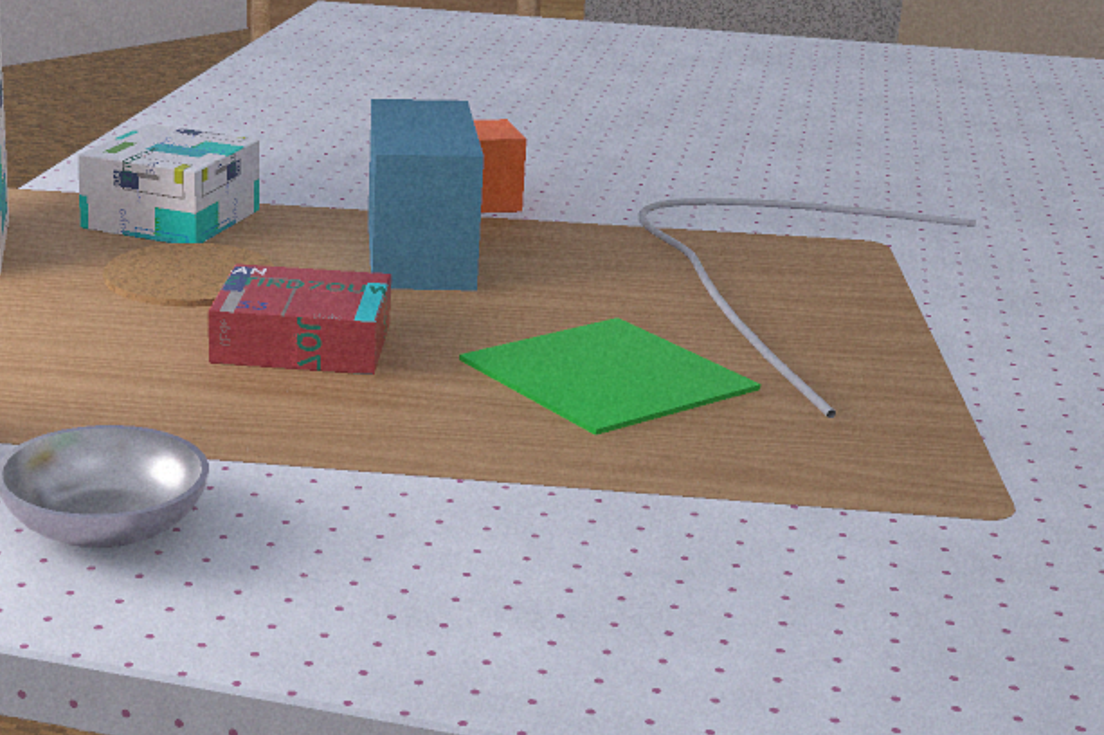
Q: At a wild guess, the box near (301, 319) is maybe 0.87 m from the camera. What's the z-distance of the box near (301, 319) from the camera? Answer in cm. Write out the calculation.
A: Real size ≈ 8.7 cm
Edge pixels: (209, 313), (387, 324)
Size in pixels = sqrt((387 - 209)^2 + (324 - 313)^2) = 178 px
Focal length ≈ 1790 px
Distance from the camera = focal length * real size / size in pixels = 1790 * 8.7 / 178 = 87.5 cm
